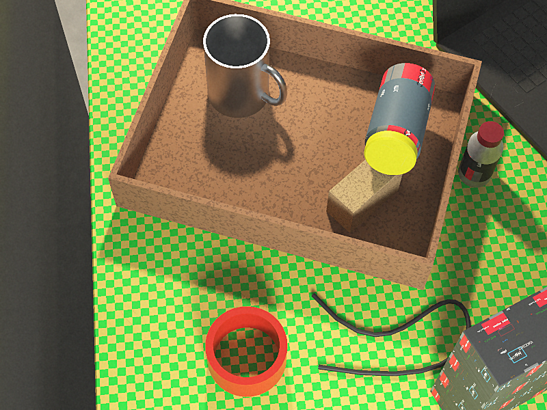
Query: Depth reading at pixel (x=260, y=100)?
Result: 128.4 cm.
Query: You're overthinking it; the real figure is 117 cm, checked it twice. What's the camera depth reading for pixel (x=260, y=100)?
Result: 117 cm.
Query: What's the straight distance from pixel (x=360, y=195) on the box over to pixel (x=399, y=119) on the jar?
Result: 9.4 cm.
